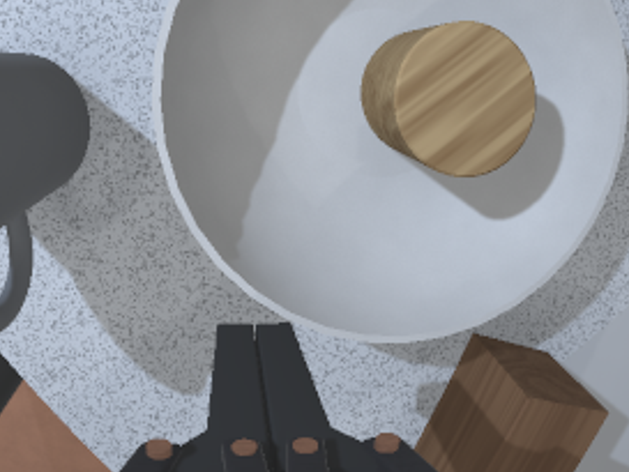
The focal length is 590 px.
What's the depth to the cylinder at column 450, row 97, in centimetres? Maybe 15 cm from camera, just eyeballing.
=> approx. 19.2 cm
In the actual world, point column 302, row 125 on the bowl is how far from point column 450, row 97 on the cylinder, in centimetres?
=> approx. 7.3 cm
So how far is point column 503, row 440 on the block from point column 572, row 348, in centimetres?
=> approx. 9.6 cm
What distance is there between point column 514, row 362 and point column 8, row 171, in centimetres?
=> approx. 22.6 cm
